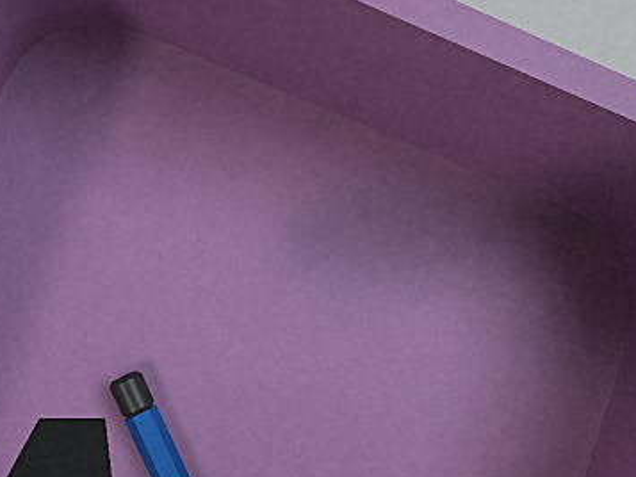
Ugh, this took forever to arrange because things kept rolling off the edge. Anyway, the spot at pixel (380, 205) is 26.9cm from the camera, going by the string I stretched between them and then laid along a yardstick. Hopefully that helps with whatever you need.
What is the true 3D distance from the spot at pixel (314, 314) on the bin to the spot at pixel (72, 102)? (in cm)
8.3 centimetres

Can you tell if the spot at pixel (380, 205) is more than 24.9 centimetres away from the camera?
yes

